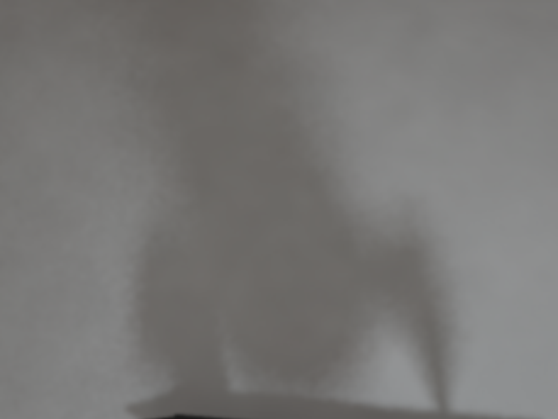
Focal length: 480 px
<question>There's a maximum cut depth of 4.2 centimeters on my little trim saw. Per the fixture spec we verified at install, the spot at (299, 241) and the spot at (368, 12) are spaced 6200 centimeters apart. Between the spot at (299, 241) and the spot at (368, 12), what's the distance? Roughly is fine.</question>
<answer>Roughly 21 centimeters. The 6200 centimeters figure must have the wrong number or unit.</answer>
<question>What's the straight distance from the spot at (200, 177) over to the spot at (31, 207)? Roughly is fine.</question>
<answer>about 8 centimeters</answer>
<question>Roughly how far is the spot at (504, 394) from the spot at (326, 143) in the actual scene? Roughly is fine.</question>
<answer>about 14 centimeters</answer>
